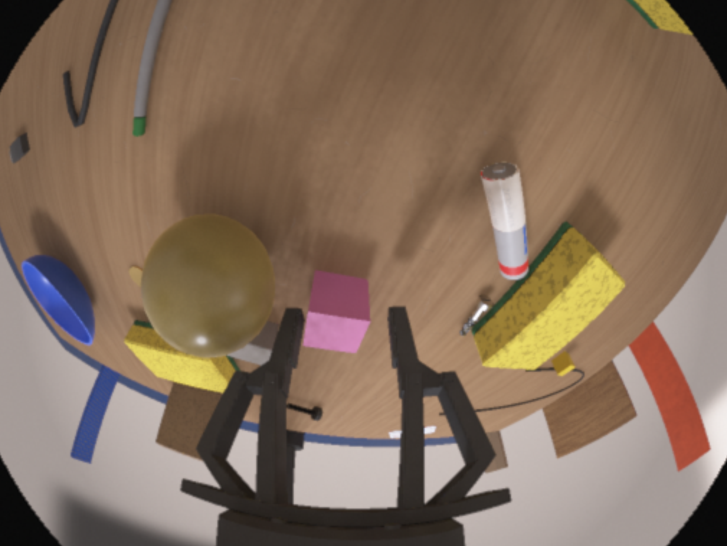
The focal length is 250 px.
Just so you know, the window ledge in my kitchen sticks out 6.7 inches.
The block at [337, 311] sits 4.9 inches from the camera.
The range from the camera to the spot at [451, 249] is 5.3 inches.
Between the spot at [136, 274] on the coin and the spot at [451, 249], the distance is 8.7 inches.
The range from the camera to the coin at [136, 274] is 5.4 inches.
